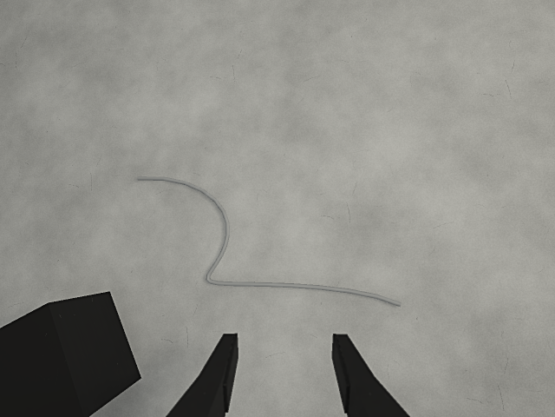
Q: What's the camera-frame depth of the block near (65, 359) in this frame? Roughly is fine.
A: 0.17 m
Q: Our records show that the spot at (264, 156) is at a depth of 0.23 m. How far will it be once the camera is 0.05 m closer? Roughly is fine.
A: 0.18 m
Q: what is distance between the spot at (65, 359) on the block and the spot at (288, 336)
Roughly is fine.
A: 0.14 m
